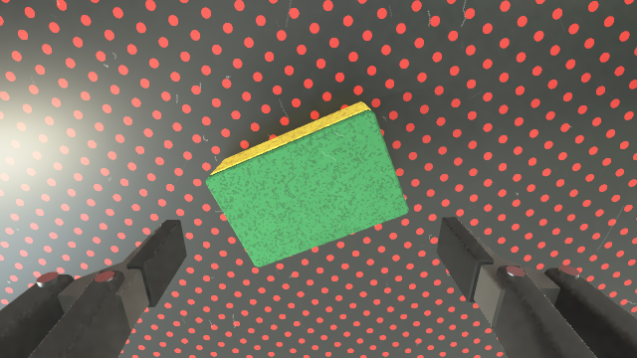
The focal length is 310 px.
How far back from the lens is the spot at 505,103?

About 0.199 m

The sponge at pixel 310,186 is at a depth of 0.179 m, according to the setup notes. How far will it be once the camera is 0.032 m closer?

0.147 m

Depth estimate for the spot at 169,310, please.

About 0.26 m

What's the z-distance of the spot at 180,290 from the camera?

About 0.253 m

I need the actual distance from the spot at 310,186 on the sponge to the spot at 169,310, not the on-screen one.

About 0.178 m

